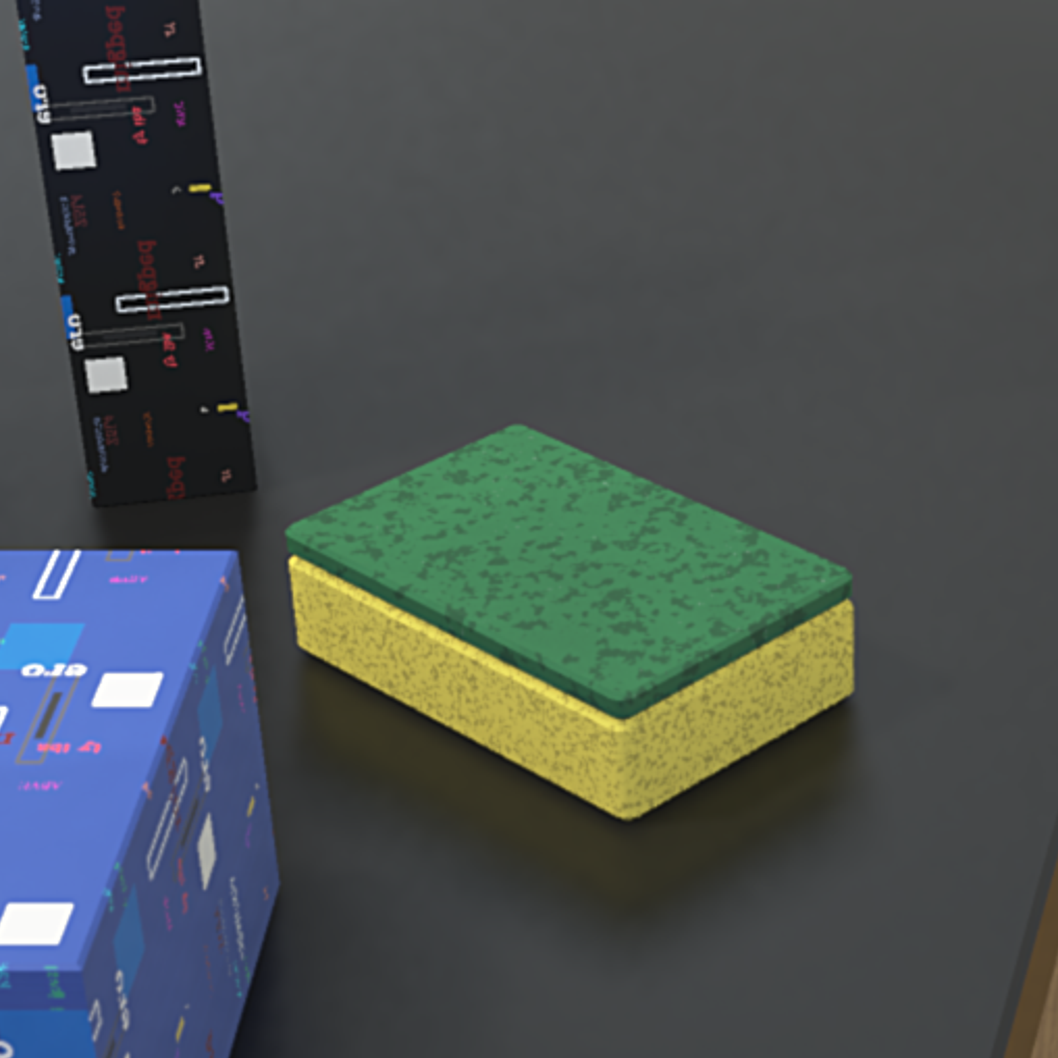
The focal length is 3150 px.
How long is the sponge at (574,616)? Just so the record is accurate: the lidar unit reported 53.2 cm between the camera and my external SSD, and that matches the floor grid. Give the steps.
Depth ≈ 64.8 cm
Endpoints: (322, 511), (799, 722)
Apparent size = sqrt((799 - 322)^2 + (722 - 511)^2) = 522 px
True size = depth * apparent size / focal length = 64.8 * 522 / 3150 = 10.7 cm
